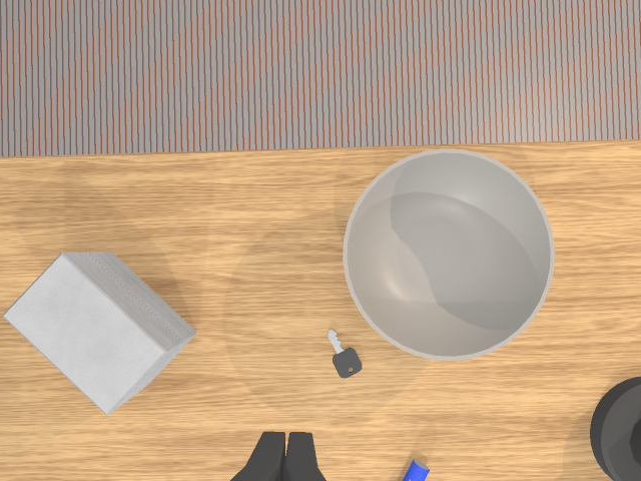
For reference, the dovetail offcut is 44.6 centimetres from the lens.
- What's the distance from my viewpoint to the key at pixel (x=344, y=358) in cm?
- 42.2 centimetres, roughly.
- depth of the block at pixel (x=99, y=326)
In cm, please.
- Somewhere near 34.2 centimetres.
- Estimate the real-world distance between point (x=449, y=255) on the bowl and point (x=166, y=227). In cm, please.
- approx 22.1 centimetres
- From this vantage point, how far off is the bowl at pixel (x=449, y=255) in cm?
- Somewhere near 42.3 centimetres.
